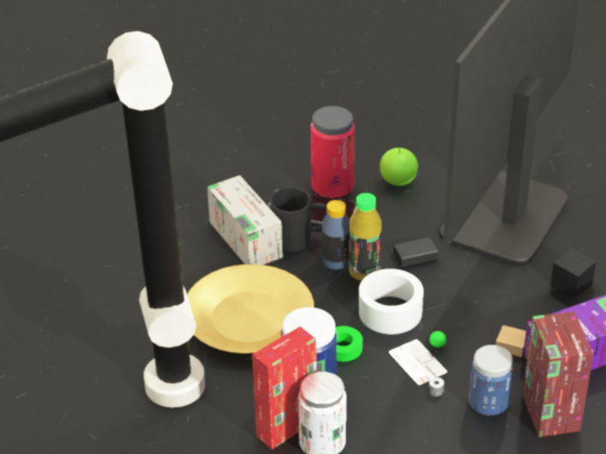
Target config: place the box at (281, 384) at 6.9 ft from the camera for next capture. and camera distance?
6.8 ft
